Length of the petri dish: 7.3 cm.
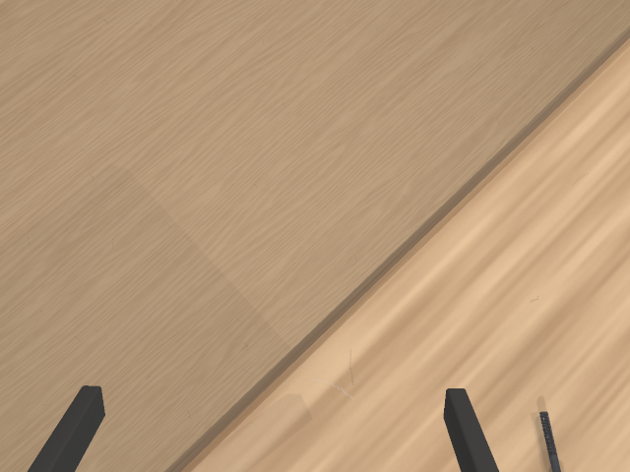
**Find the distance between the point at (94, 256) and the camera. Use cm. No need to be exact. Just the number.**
92

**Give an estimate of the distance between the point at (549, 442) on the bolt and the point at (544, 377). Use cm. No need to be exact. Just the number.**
2

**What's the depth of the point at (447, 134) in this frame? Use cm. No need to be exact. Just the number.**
104

